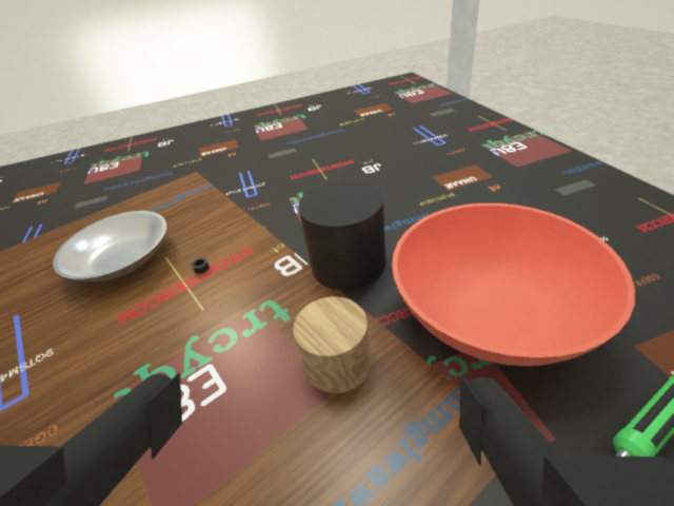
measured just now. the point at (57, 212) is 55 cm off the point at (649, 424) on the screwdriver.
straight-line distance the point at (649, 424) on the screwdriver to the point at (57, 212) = 55 cm.
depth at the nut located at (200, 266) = 32 cm.
